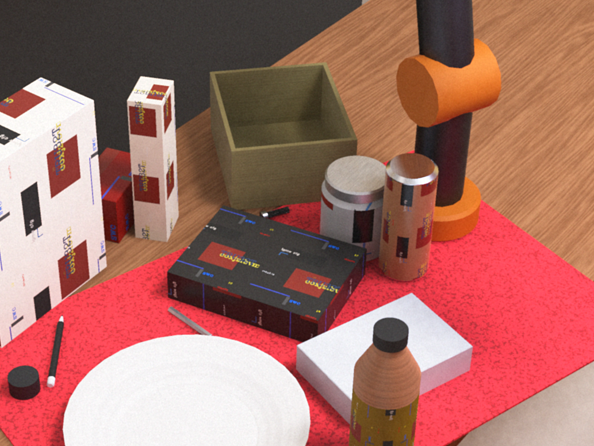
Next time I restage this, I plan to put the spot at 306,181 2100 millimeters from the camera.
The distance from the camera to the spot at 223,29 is 2087 millimeters.
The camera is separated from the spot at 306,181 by 1546 millimeters.
